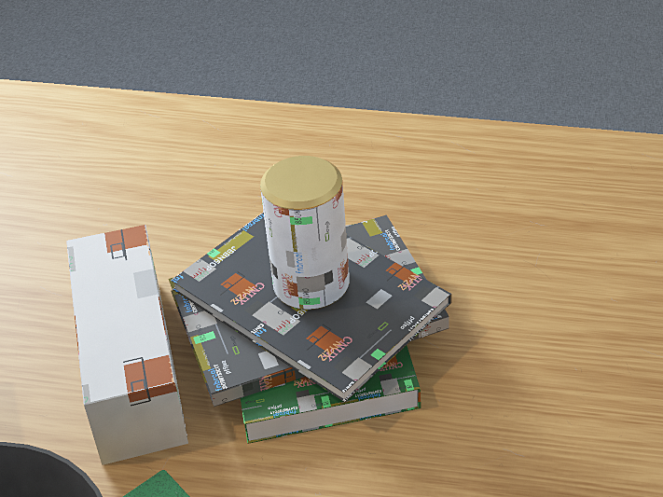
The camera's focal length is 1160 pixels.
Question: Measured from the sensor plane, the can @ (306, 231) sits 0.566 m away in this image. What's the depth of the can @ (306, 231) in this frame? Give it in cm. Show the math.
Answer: Distance ≈ 56.6 cm (as stated)
So the depth is 56.6 cm.
